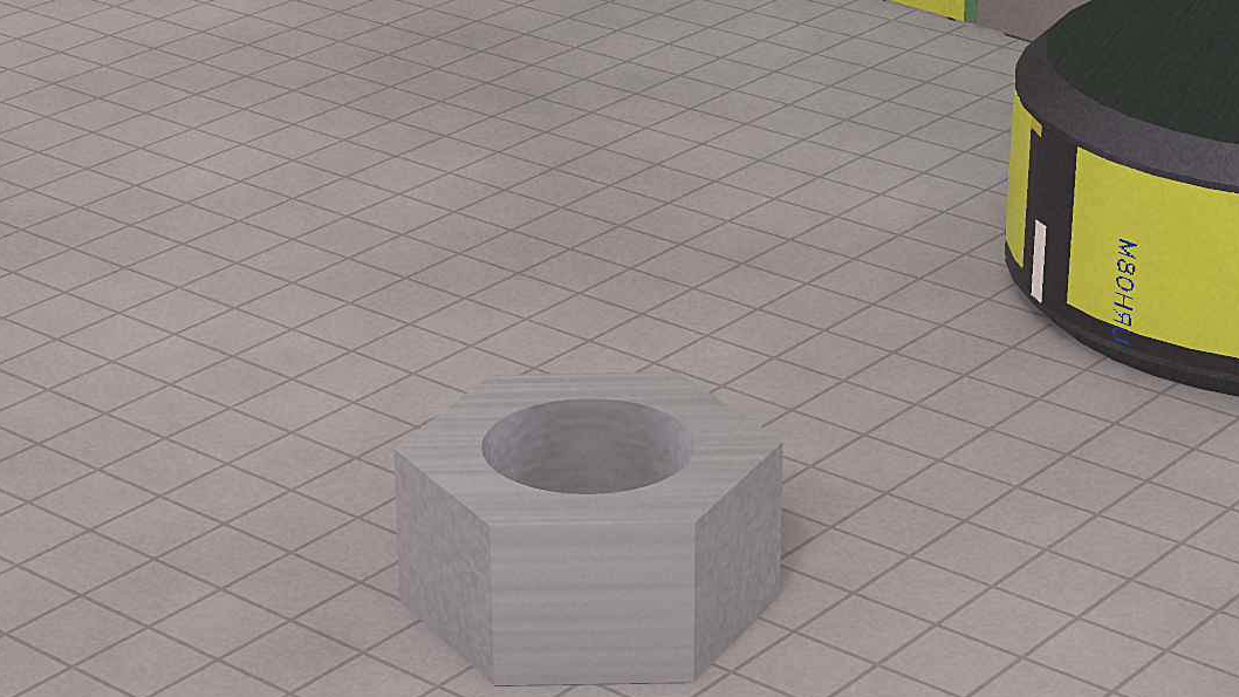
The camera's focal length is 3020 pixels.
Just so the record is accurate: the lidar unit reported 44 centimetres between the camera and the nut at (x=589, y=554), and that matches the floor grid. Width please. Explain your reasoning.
Distance ≈ 44.0 cm (given)
Opposite edges: (397, 532), (780, 525)
Apparent size = sqrt((780 - 397)^2 + (532 - 525)^2) = 383 px
Actual size = distance * apparent size / focal length = 44.0 * 383 / 3020 = 5.6 cm
